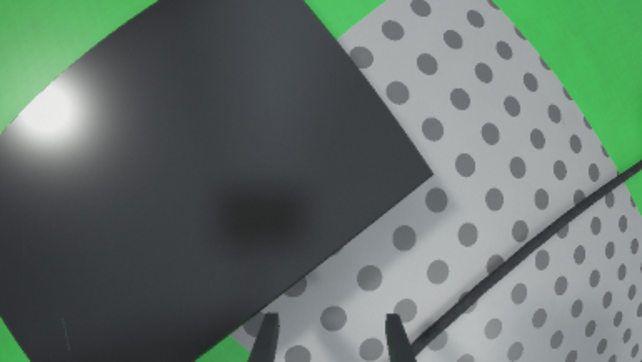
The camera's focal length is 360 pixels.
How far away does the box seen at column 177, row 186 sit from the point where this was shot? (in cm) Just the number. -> 10.4
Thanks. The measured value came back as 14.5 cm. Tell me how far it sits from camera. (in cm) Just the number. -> 14.5
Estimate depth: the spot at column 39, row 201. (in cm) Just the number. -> 13.4
